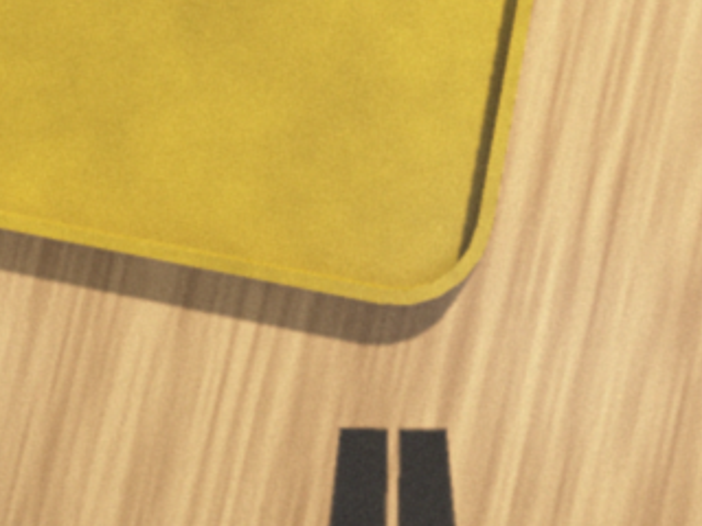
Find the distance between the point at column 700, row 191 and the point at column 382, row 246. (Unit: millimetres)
105 mm

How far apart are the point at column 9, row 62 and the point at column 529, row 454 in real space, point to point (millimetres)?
225 mm

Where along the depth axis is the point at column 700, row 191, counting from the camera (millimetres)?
293 mm

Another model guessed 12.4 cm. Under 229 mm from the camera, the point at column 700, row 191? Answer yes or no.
no

